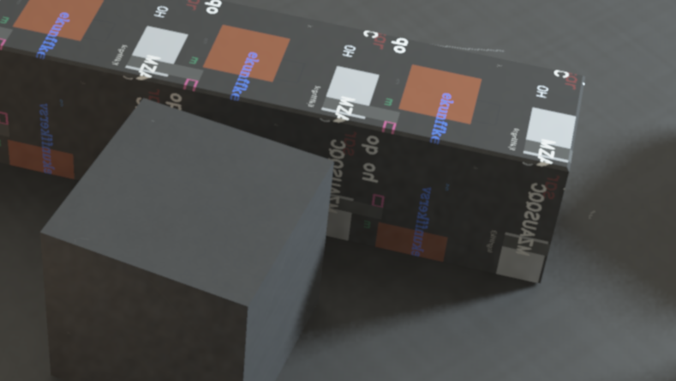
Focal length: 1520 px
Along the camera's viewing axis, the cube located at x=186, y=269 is 339 millimeters out.
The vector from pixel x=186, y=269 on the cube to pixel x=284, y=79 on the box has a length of 79 millimeters.
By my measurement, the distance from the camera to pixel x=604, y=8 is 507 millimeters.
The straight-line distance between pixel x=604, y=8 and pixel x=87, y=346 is 228 millimeters.
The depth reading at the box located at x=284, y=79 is 400 millimeters.
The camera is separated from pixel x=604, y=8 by 507 millimeters.
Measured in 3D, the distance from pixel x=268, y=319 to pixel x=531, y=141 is 86 millimeters.
